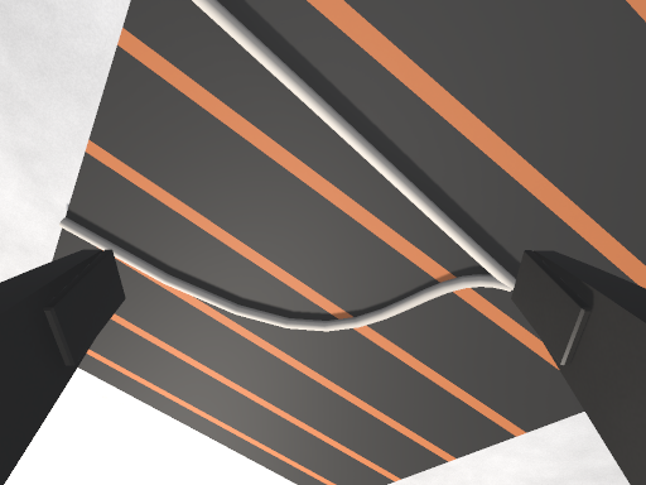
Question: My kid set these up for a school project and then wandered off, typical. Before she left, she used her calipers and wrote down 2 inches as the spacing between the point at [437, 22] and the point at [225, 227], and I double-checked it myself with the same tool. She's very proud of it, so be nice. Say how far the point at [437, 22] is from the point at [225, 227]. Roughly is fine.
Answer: 2 inches

